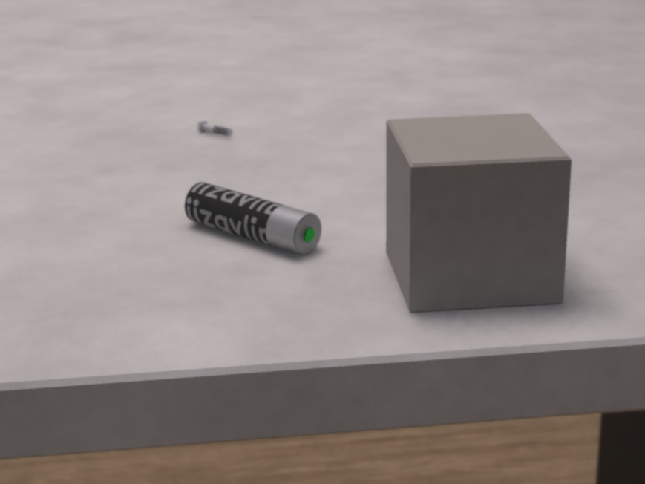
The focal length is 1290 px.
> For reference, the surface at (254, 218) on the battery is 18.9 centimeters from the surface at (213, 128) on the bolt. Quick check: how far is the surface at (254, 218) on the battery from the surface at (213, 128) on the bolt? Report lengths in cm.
18.9 centimeters
